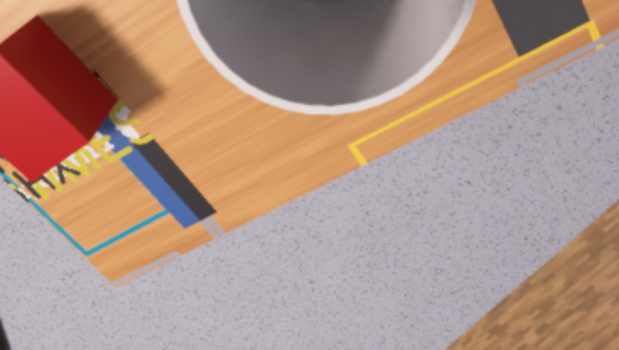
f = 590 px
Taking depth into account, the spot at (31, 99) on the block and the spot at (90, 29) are 5 centimeters apart.
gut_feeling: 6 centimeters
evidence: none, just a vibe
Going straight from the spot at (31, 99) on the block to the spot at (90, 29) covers 5 centimeters.
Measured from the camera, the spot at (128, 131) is 33 centimeters away.
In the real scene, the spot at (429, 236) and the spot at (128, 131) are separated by 19 centimeters, point to point.
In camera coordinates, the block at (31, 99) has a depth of 27 centimeters.
